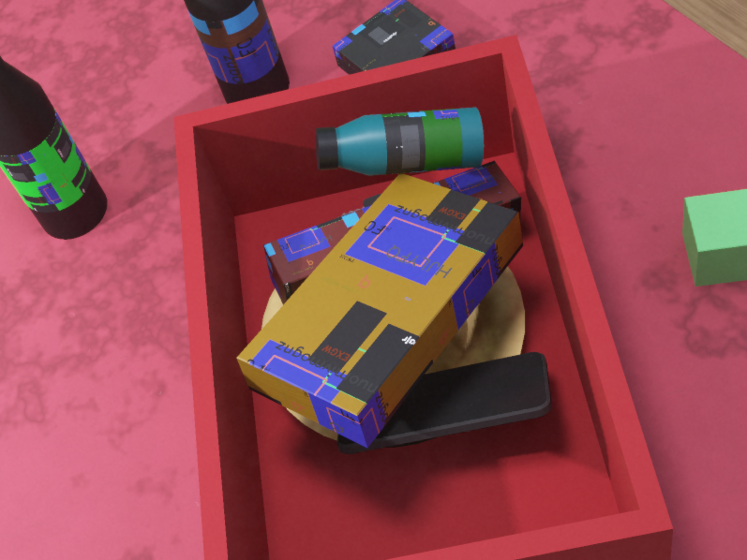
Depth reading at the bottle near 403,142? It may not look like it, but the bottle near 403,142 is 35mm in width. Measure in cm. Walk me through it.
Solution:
Actual span = 3.5 cm (your figure)
Edge pixels: (397, 112), (401, 172)
Span in the image = √((401 − 397)² + (172 − 112)²) = 60 px
Focal length ≈ 1200 px
Depth = focal length × actual span ÷ span in the image = 1200 × 3.5 ÷ 60 = 70.0 cm
